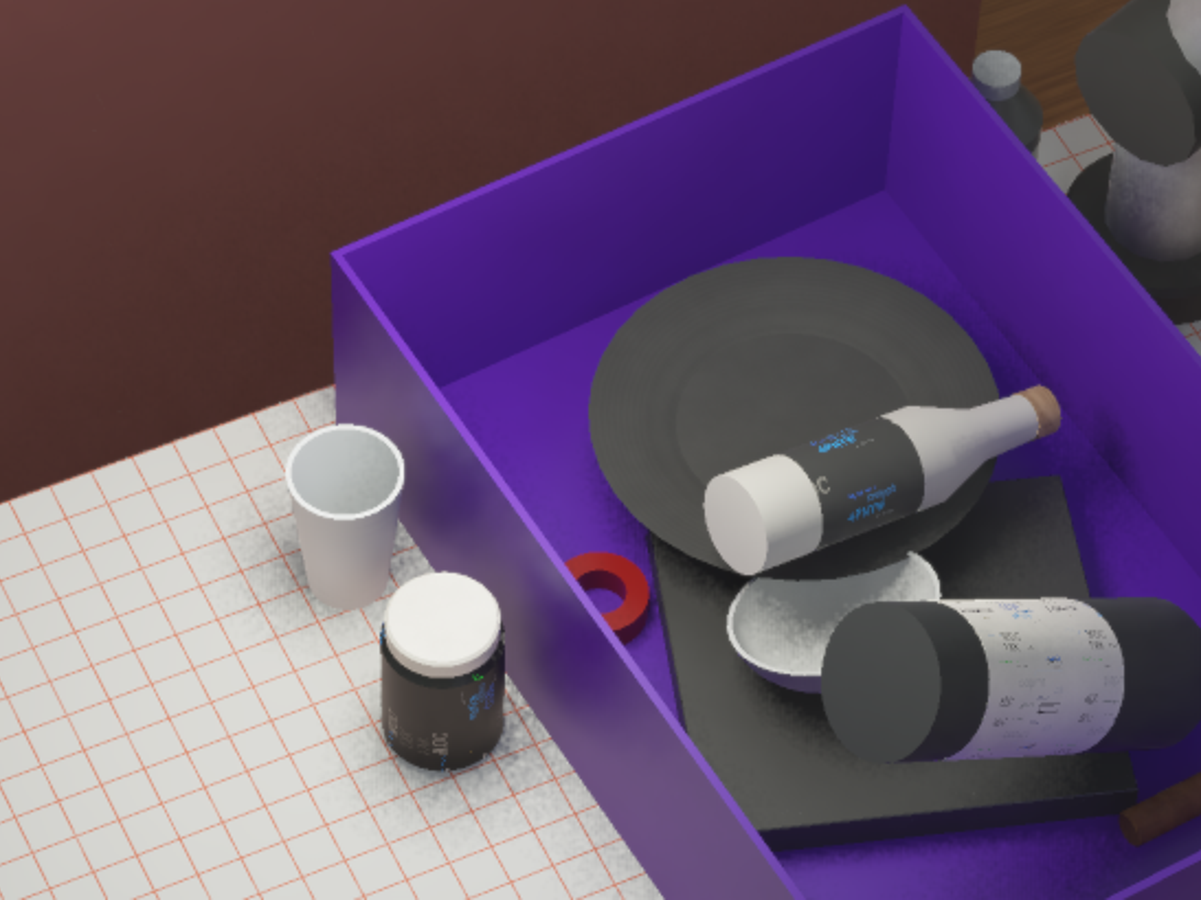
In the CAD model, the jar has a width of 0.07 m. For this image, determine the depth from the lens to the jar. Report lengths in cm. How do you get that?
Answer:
Real size ≈ 7.0 cm (from the question)
Edges: (380, 671), (503, 671)
Size in the image = 503 - 380 = 123 px
Focal length ≈ 5020 px
Distance from the camera = focal length * real size / size in the image = 5020 * 7.0 / 123 = 285.7 cm
